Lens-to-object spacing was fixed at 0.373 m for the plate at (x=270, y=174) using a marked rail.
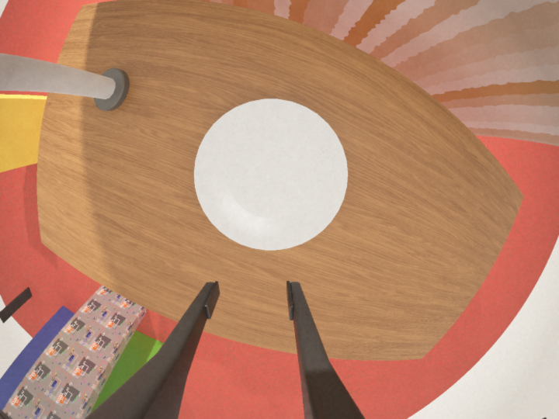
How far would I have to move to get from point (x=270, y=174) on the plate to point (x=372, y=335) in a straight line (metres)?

0.528

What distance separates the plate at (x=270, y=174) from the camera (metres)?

0.373

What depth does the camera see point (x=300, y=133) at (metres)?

0.349

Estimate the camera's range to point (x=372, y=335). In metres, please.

0.519

